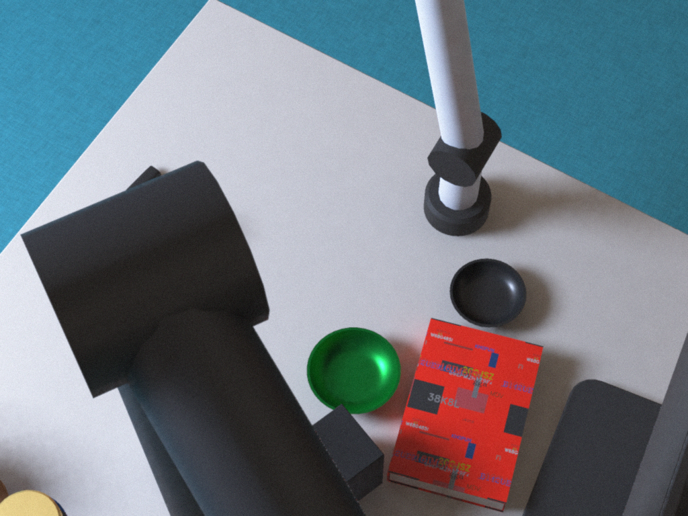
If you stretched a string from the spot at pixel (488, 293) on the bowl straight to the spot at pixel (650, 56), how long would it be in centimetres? 117.3
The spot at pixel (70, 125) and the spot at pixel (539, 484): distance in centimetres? 134.2
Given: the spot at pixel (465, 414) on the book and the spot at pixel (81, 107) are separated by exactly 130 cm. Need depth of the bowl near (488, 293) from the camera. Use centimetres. 146.2
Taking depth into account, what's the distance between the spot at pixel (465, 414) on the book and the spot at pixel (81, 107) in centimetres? 130
